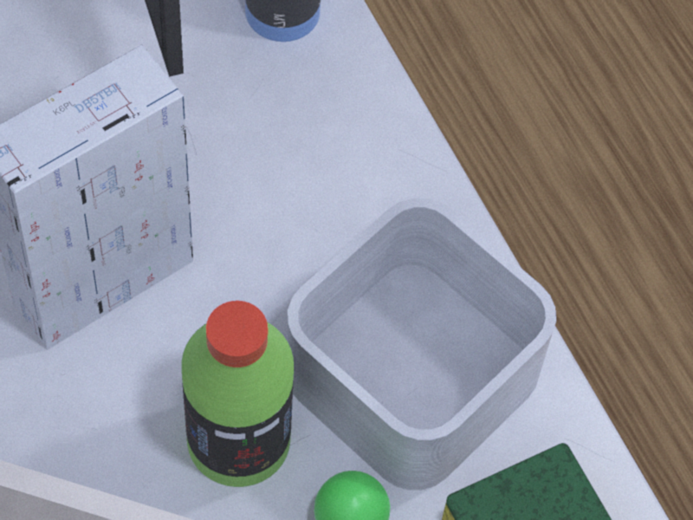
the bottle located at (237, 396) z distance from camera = 97.4 centimetres.
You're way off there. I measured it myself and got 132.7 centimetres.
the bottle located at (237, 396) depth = 132.7 centimetres.
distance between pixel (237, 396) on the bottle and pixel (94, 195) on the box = 17.1 centimetres.
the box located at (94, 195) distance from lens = 135.5 centimetres.
